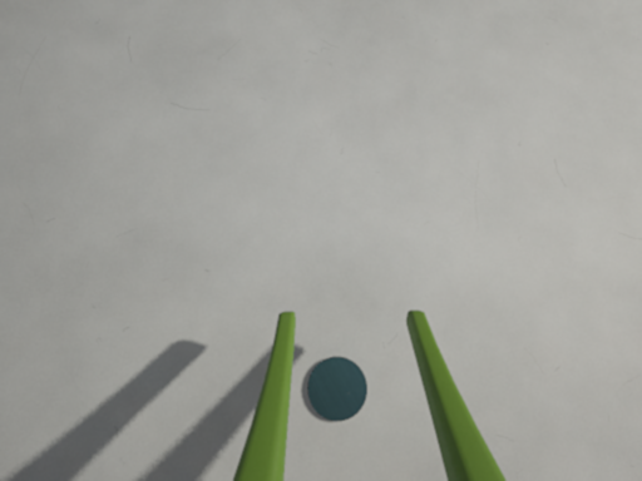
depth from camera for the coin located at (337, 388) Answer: roughly 14.5 cm
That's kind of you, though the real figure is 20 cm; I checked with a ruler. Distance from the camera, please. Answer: 20 cm
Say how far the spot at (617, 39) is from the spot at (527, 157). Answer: roughly 15.6 cm
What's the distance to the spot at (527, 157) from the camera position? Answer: roughly 25.6 cm
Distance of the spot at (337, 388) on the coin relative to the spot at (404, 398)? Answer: roughly 4.1 cm
